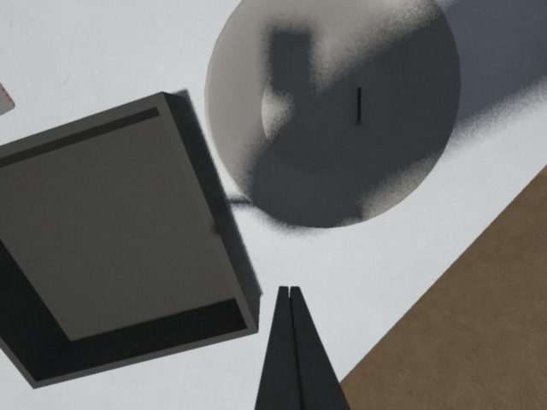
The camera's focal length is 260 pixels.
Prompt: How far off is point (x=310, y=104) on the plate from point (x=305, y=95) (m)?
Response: 0.007 metres

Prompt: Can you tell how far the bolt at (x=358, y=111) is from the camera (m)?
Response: 0.176 metres

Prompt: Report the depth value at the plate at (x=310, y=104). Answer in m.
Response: 0.177 metres

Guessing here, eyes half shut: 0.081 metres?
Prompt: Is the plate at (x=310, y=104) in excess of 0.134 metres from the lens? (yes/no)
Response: Yes

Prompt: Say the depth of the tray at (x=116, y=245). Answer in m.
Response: 0.208 metres

